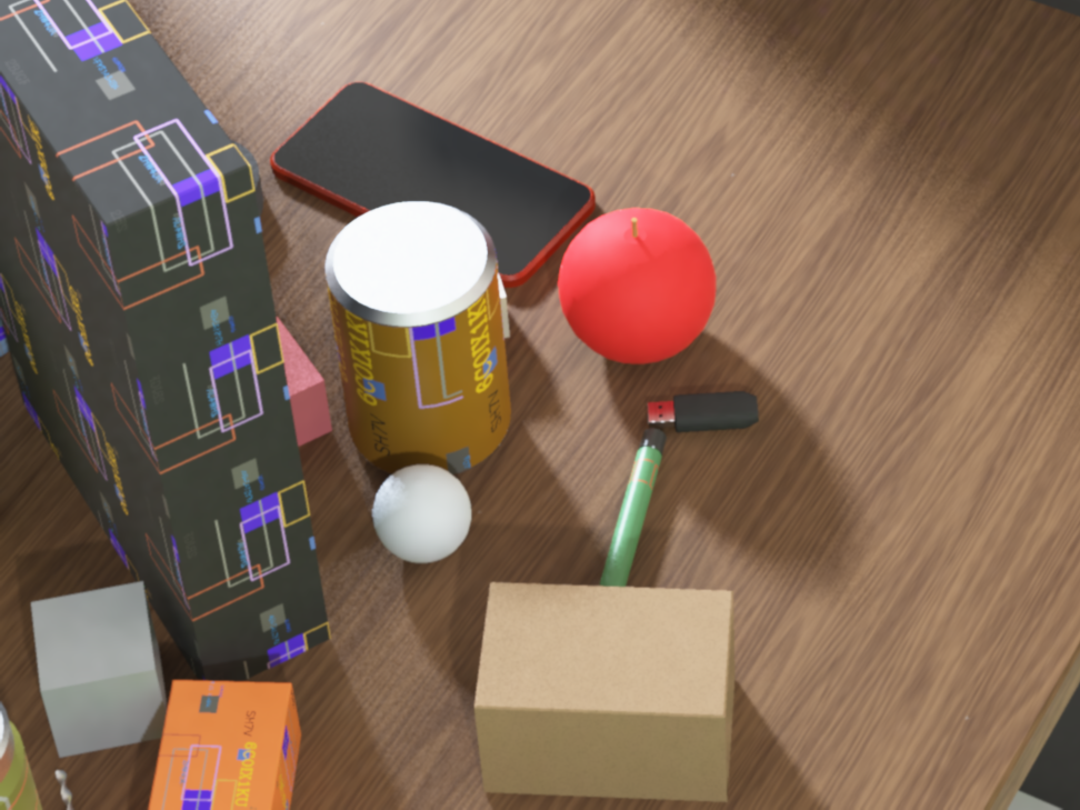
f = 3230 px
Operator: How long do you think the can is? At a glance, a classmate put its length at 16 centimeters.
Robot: 12 centimeters.
